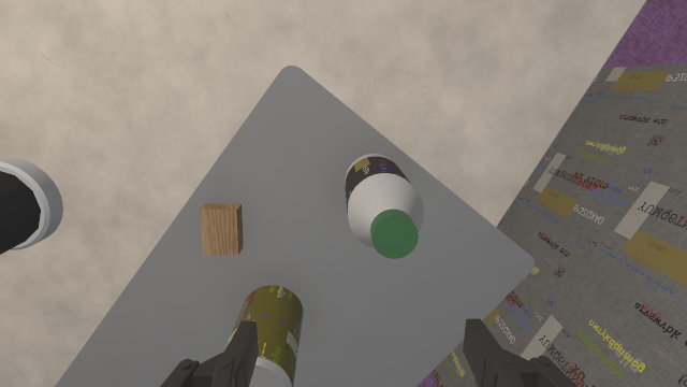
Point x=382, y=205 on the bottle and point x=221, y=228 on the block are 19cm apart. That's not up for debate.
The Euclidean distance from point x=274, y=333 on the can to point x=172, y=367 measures 19cm.
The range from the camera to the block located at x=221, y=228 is 38cm.
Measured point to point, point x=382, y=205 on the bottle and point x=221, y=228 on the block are 19cm apart.
